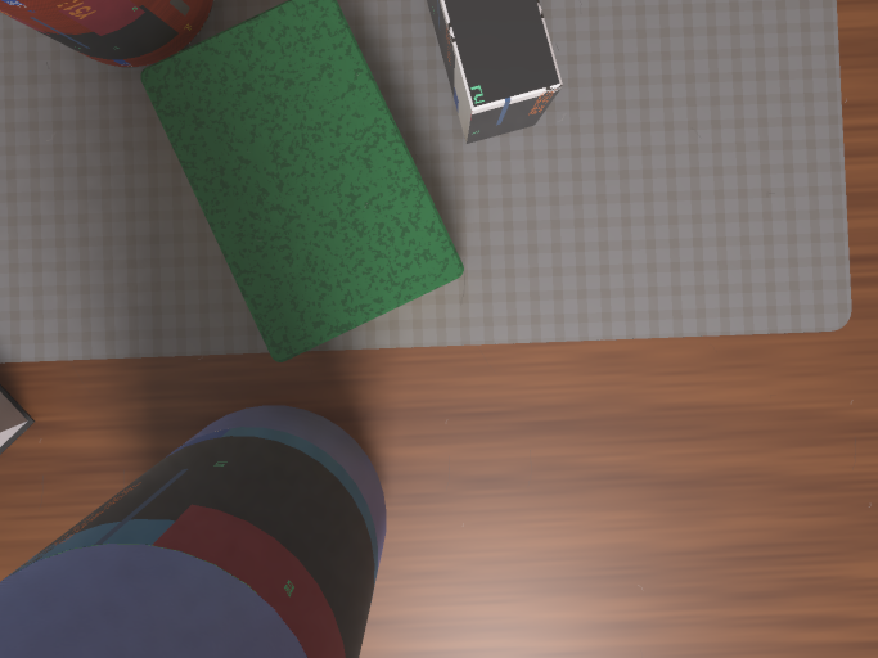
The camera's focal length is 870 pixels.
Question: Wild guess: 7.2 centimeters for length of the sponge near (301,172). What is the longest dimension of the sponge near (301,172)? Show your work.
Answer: Depth ~ 29.9 cm
Edge pixels: (233, 27), (371, 319)
Apparent span = sqrt((371 - 233)**2 + (319 - 27)**2) = 323 px
True span = depth * apparent span / focal length = 29.9 * 323 / 870 = 11.1 cm
